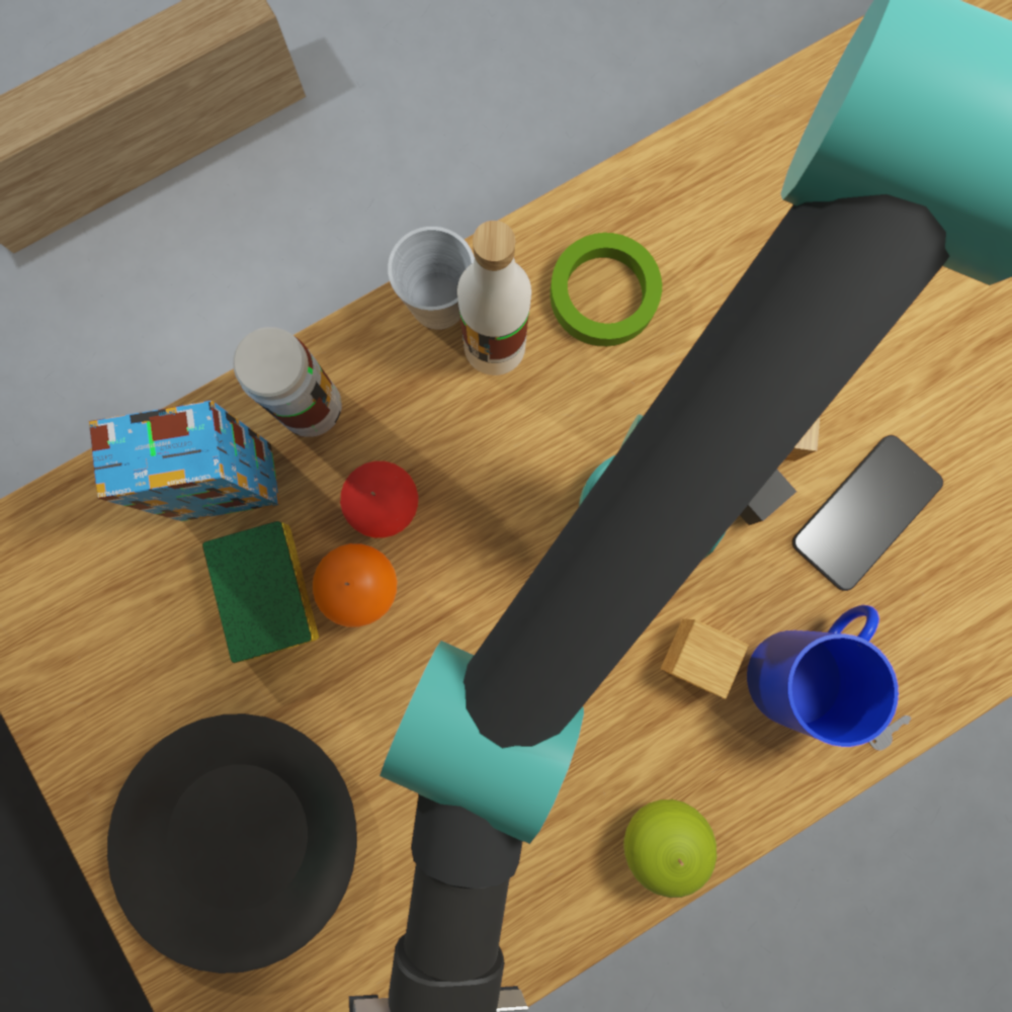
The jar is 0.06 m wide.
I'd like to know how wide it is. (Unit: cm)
6 cm
